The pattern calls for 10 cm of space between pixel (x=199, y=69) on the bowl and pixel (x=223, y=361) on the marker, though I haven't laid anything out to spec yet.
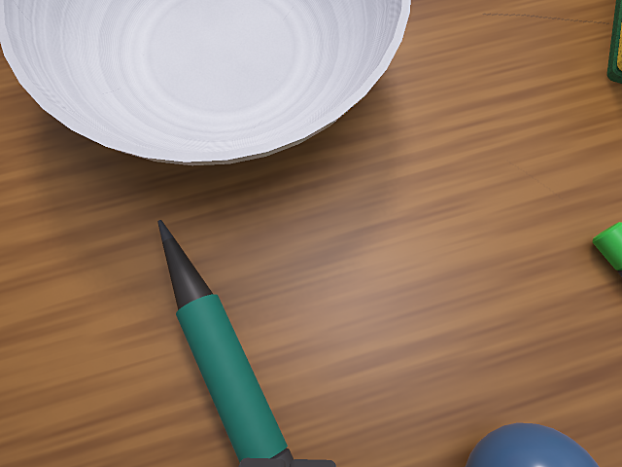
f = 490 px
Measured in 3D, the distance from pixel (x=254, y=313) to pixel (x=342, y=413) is 4.6 cm.
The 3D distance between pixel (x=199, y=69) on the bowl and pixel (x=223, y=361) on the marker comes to 12.1 cm.
